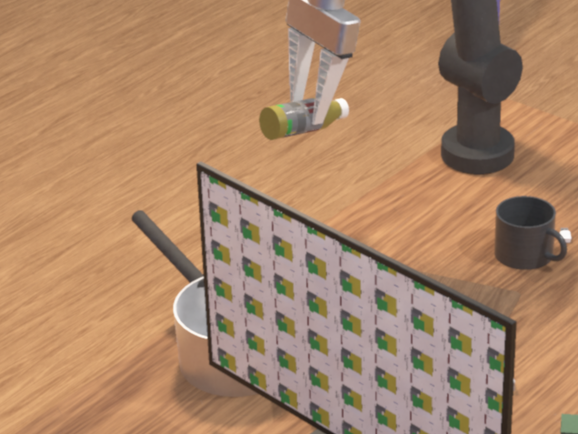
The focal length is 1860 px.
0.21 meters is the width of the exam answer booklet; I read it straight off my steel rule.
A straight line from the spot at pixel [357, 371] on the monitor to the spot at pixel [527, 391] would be 0.38 meters long.
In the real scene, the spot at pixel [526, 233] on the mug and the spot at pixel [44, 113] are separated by 2.04 meters, point to point.
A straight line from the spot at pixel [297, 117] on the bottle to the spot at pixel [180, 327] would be 0.39 meters long.
